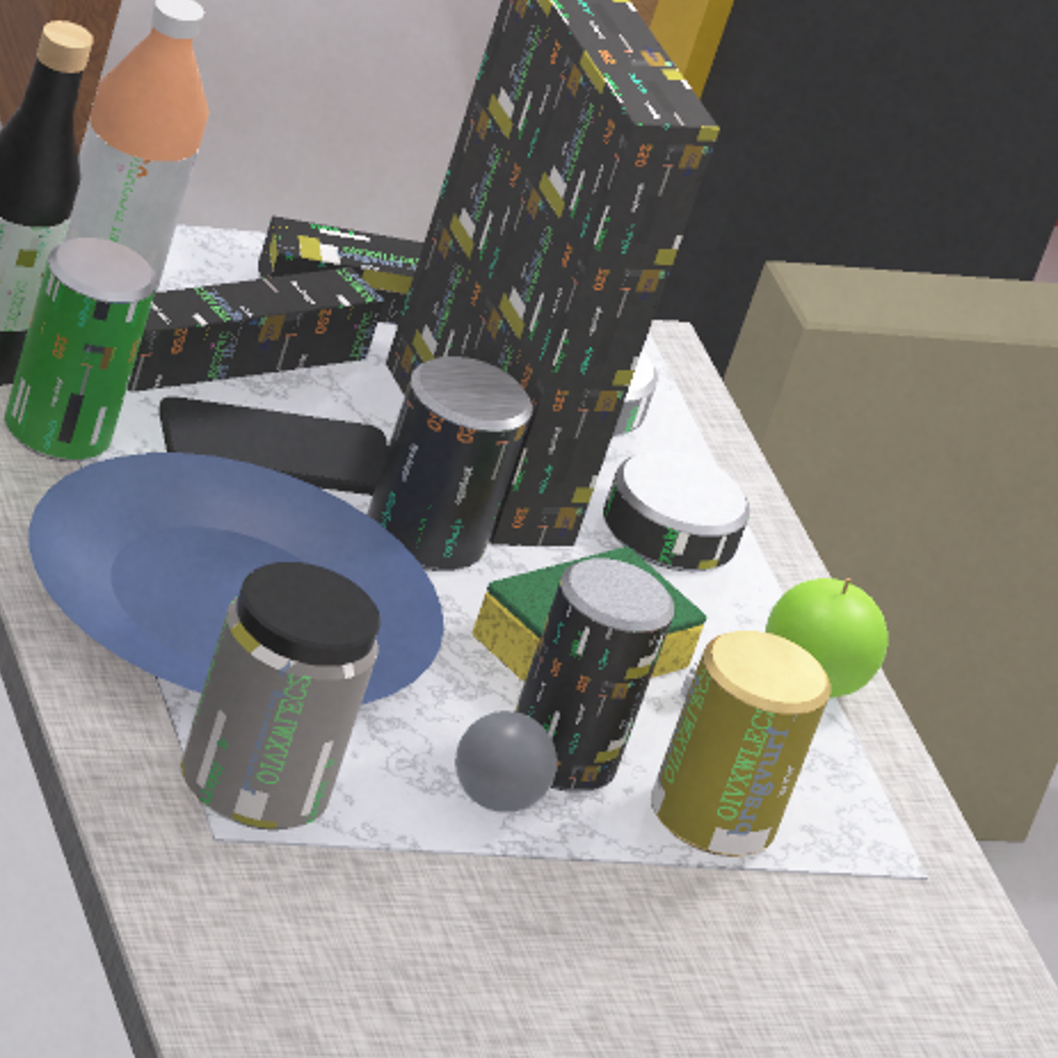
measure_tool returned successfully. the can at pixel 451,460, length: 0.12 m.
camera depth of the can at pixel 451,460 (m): 3.21
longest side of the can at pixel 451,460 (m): 0.12
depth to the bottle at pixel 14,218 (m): 3.25
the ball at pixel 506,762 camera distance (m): 3.04
